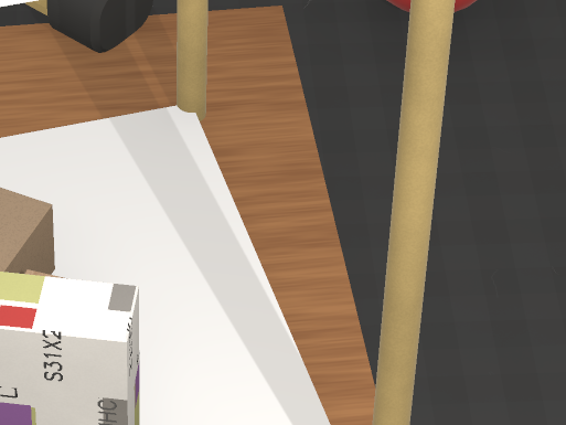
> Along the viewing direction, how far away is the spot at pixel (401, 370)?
832 millimetres.
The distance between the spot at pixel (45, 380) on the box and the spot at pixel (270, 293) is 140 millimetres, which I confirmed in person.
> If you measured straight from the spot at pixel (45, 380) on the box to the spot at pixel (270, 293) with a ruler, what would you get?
140 millimetres.
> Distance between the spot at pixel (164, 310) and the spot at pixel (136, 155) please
89 millimetres.
